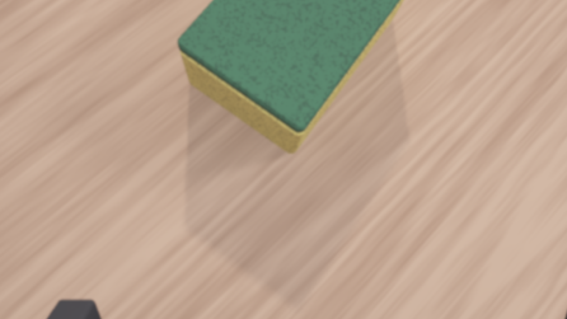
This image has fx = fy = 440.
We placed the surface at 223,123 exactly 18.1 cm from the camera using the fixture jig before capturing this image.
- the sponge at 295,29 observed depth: 15.6 cm
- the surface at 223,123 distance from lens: 18.1 cm
